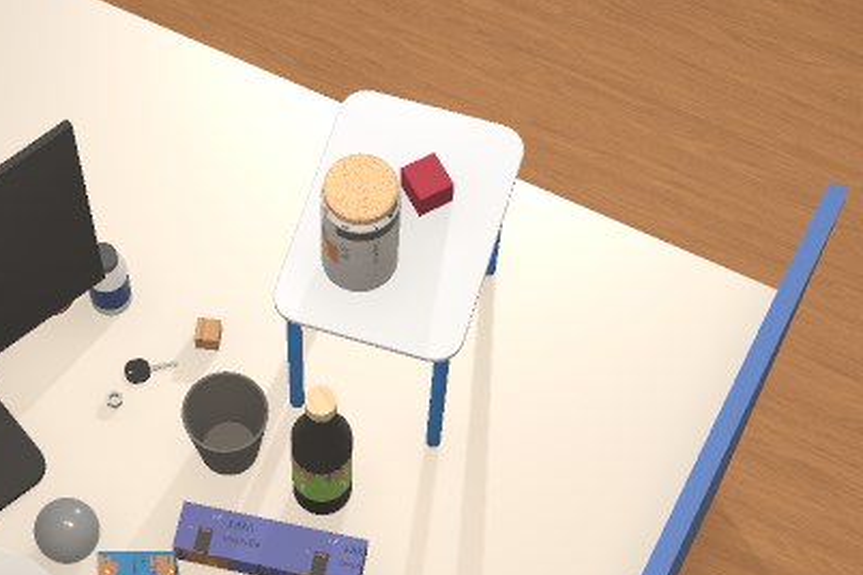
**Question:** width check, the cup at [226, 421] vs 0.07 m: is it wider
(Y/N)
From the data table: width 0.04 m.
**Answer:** N

